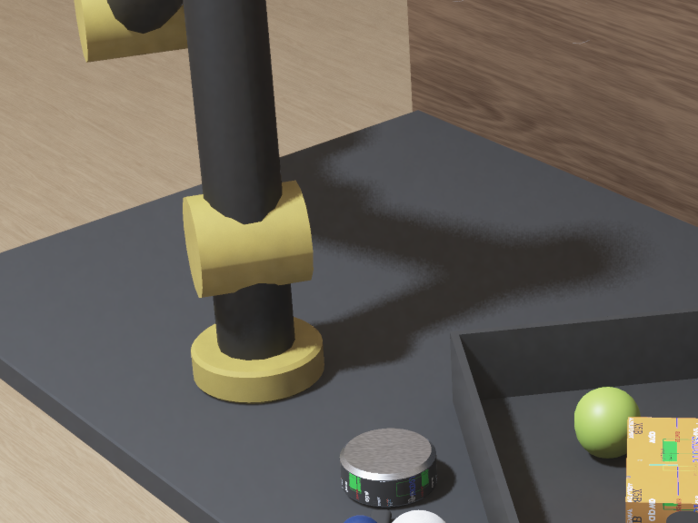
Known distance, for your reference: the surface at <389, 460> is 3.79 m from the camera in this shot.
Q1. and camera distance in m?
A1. It's 3.79 m.

